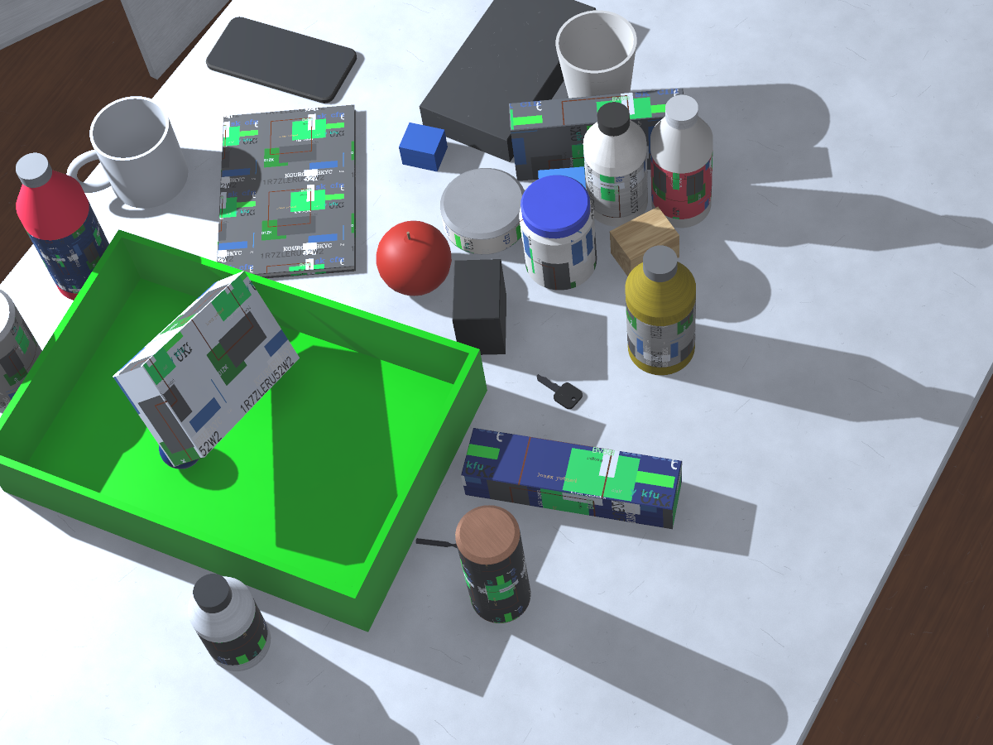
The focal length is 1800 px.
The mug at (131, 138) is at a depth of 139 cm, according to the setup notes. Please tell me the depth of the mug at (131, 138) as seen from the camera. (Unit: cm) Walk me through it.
Depth: about 139.0 cm (as stated)
Answer: 139.0 cm
